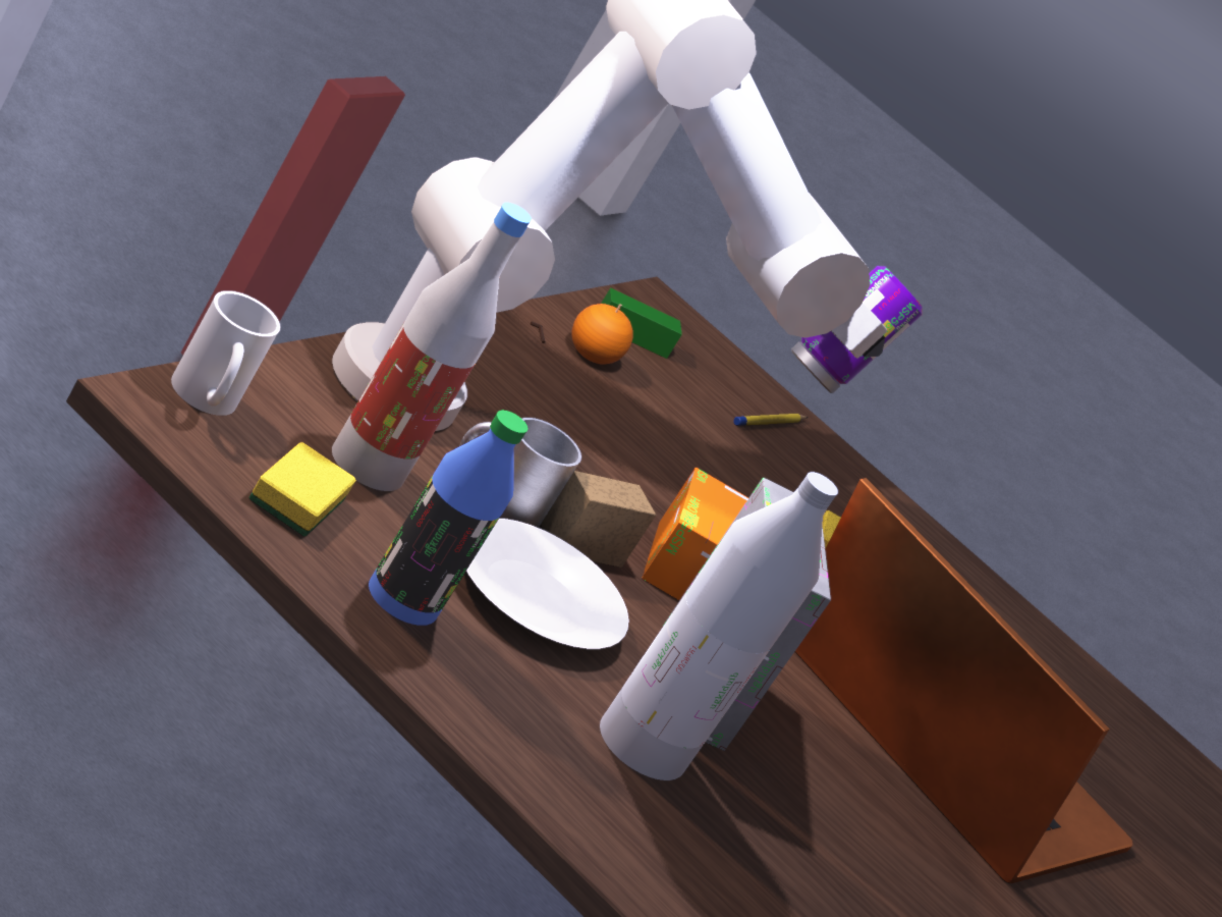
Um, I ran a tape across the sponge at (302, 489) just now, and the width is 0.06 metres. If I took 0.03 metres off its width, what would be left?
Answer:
0.03 metres
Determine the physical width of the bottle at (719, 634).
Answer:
0.08 metres
